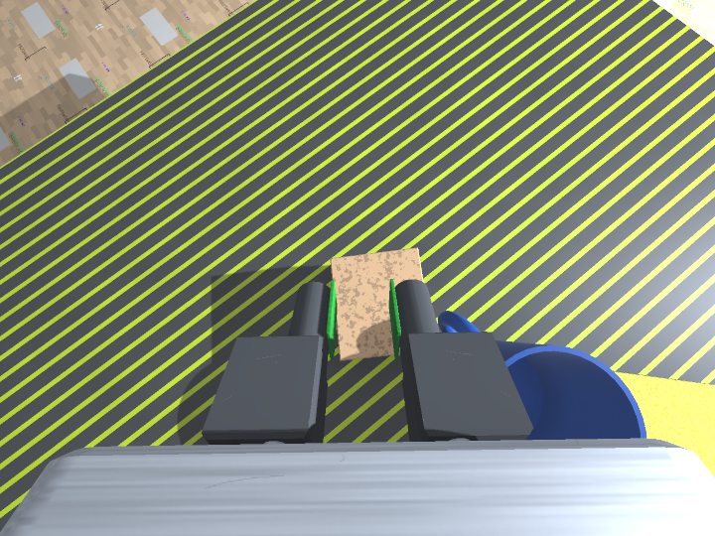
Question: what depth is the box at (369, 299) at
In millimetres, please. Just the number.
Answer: 214

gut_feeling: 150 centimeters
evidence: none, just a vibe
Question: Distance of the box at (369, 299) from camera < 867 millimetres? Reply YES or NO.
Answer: YES

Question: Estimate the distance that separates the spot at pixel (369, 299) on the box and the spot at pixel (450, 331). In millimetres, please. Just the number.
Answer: 67

